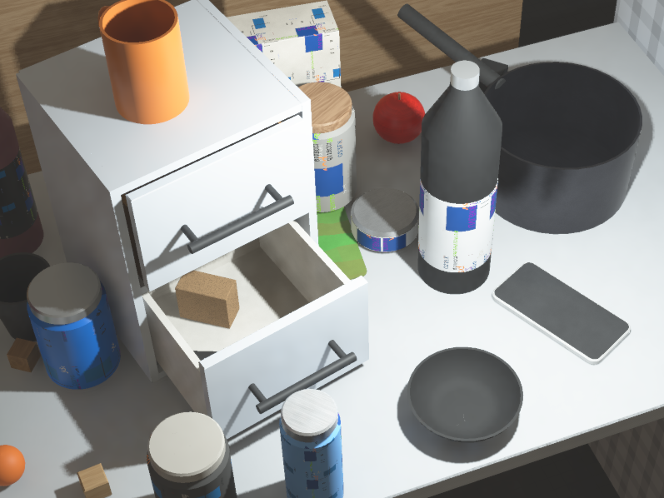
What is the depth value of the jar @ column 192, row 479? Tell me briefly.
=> 1.23 metres.
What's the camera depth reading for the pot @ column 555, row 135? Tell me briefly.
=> Close to 1.72 metres.
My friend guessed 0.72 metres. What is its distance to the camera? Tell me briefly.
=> Around 1.72 metres.
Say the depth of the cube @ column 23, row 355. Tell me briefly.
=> Its depth is about 1.47 metres.
